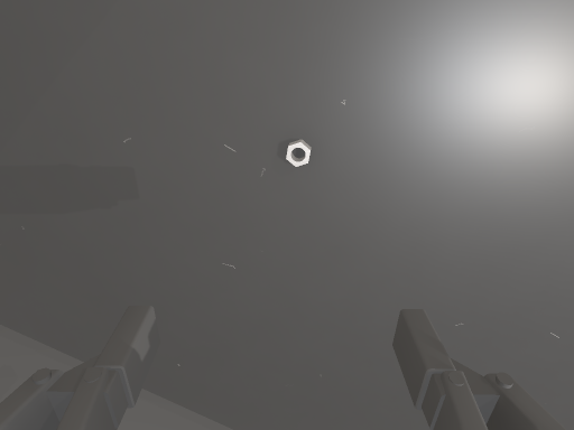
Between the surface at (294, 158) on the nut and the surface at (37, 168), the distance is 25.4 cm.
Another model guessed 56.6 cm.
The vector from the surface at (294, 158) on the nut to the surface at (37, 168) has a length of 25.4 cm.
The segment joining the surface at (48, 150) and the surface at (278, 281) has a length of 25.8 cm.
